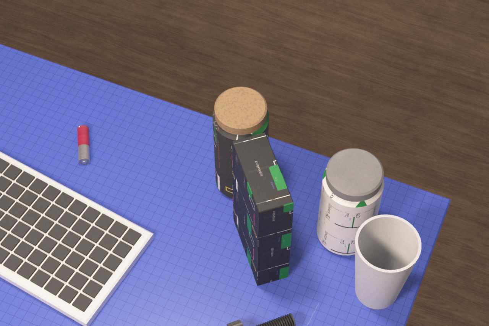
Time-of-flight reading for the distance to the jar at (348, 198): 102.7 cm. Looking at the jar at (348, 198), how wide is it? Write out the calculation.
Depth: about 102.7 cm (given)
Endpoints: (320, 196), (379, 207)
Size in the image = sqrt((379 - 320)^2 + (207 - 196)^2) = 60 px
Focal length: about 970 px
Physical size = depth * size in the image / focal length = 102.7 * 60 / 970 = 6.4 cm
